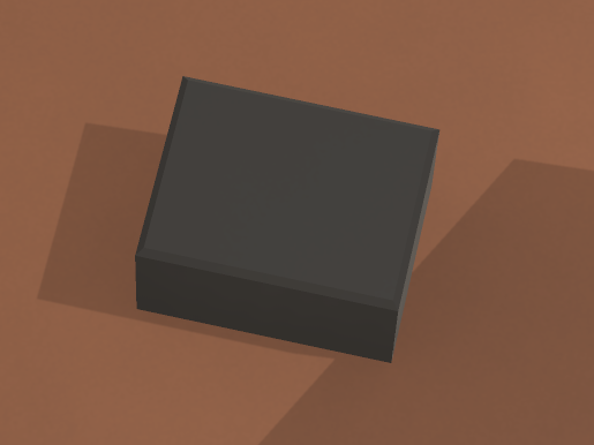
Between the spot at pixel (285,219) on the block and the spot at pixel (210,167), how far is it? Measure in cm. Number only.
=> 1.2
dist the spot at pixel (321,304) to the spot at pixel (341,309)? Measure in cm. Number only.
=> 0.3
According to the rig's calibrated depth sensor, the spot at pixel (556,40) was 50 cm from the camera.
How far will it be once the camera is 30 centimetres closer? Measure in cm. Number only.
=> 20
